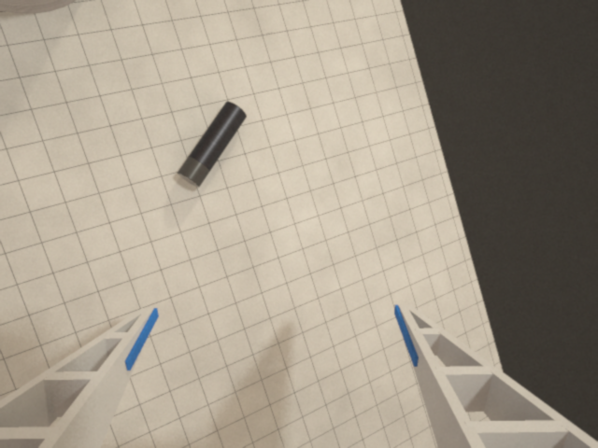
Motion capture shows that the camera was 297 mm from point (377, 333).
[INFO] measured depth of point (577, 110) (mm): 1471
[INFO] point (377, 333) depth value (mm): 297
